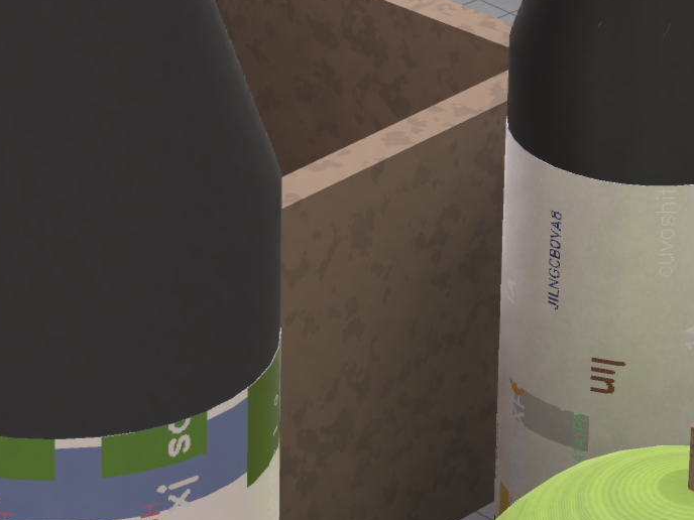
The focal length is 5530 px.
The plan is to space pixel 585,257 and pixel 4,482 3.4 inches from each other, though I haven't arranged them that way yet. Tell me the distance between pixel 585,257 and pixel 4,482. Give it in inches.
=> around 6.5 inches
